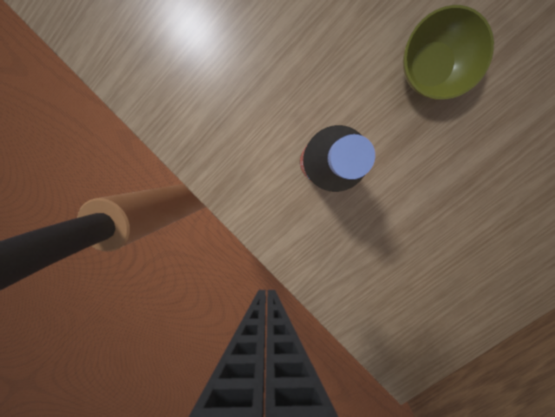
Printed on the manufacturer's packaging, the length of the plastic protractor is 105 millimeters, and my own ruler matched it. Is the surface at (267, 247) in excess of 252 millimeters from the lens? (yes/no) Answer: yes
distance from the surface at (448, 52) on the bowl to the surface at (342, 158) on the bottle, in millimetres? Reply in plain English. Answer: It comes to 297 millimeters.
